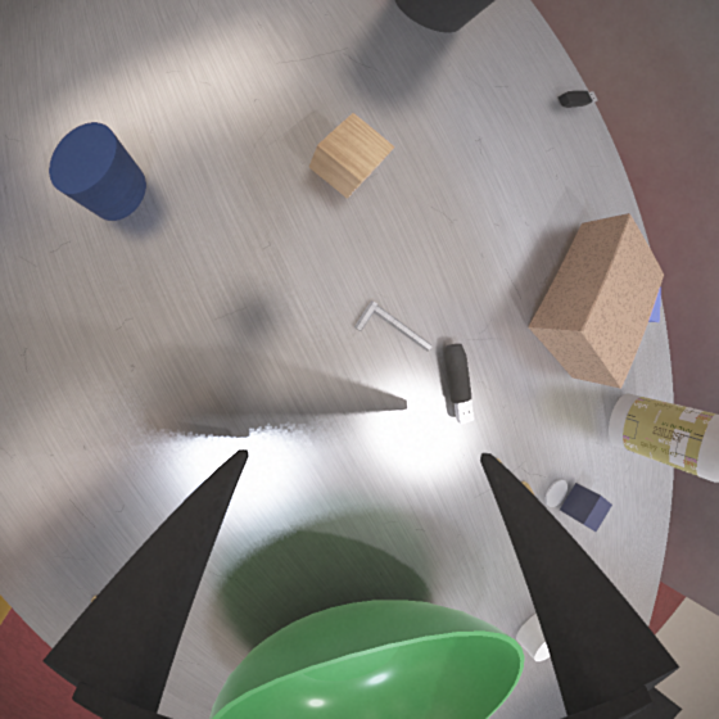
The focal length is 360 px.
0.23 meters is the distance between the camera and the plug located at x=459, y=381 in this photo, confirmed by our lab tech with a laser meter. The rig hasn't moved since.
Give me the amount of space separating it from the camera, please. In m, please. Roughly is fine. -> 0.23
